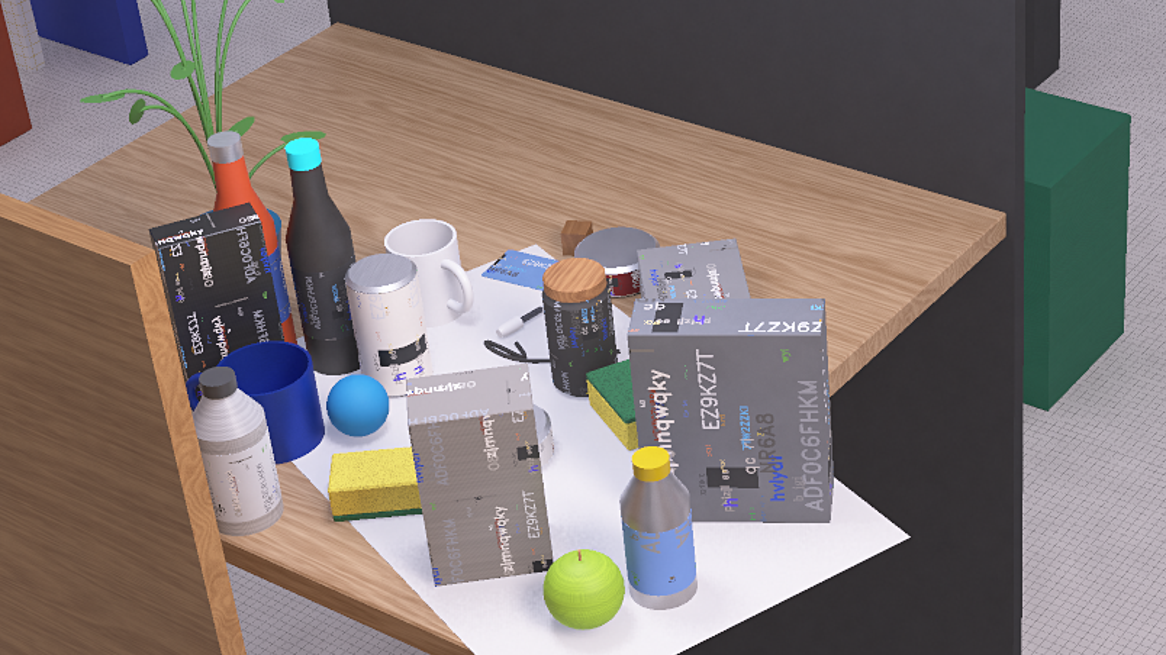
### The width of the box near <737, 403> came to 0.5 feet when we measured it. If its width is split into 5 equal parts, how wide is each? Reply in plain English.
That would be 0.1 feet.

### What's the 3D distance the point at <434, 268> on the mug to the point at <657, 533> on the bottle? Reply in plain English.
Straight line: 1.5 feet.

